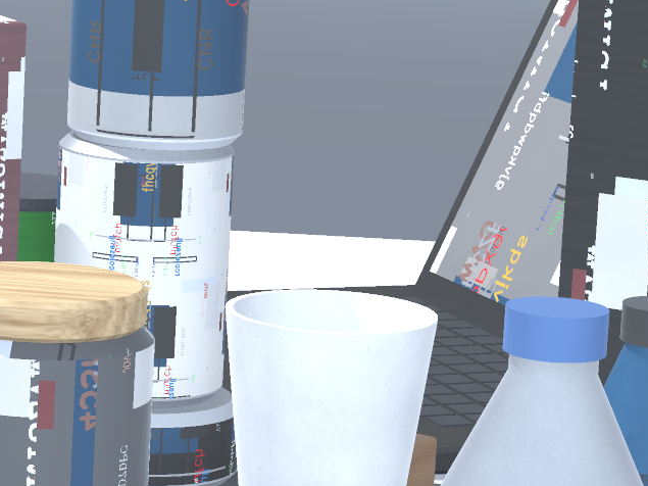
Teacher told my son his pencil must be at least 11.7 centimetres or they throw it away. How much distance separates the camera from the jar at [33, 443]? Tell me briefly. Close to 131.3 centimetres.
